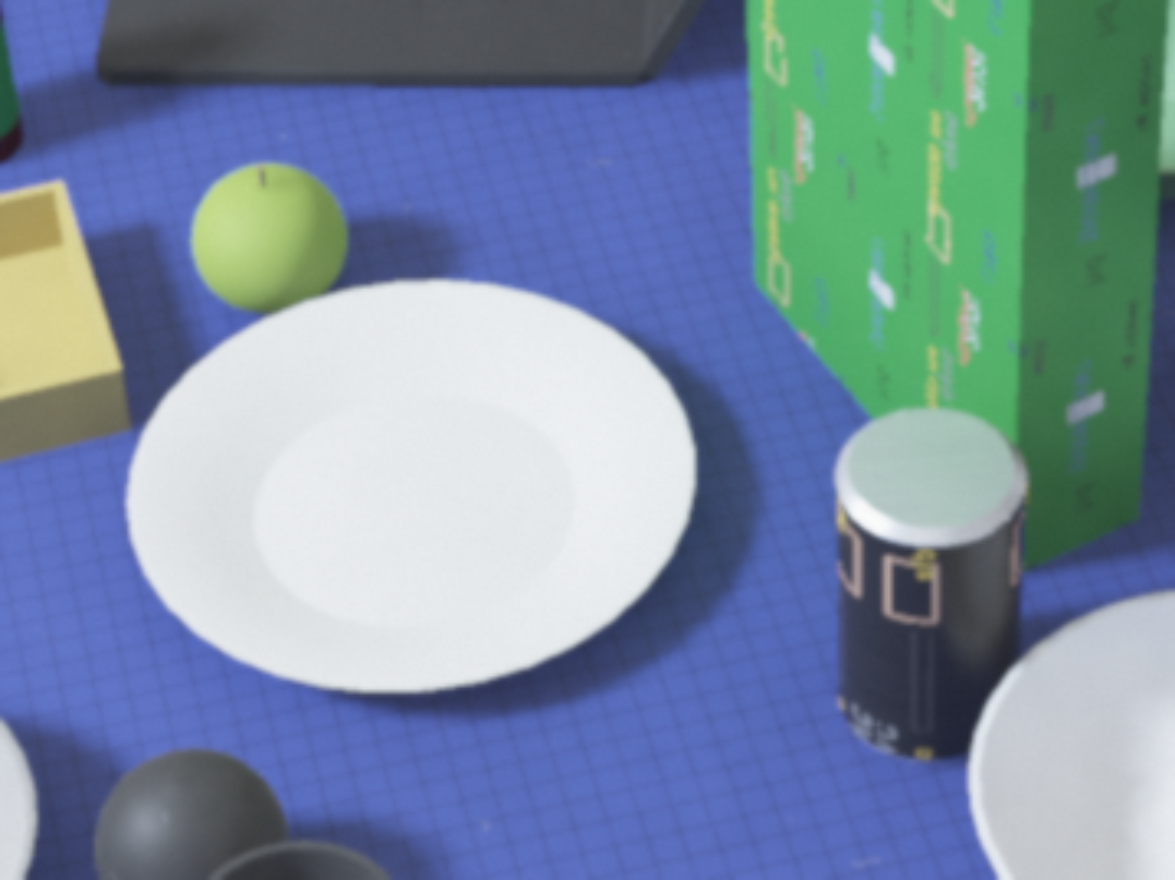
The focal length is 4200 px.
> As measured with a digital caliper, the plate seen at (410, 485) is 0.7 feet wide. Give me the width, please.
0.7 feet.
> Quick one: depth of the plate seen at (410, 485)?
About 5.3 feet.
